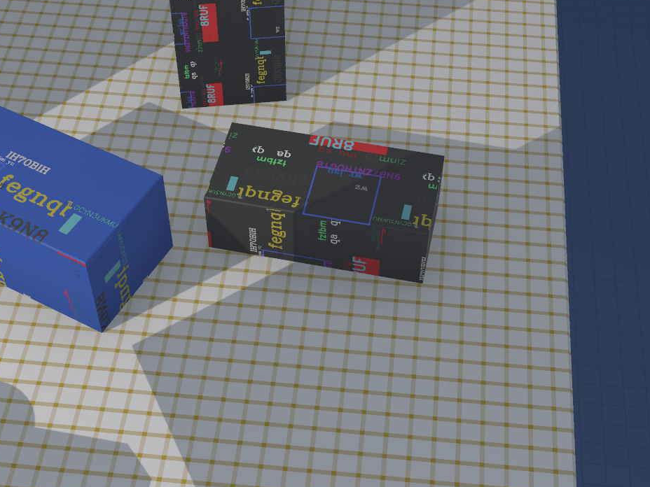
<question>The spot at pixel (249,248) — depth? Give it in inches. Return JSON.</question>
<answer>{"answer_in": 28.3}</answer>
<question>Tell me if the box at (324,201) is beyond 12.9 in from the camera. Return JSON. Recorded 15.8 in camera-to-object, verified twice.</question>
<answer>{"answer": true}</answer>
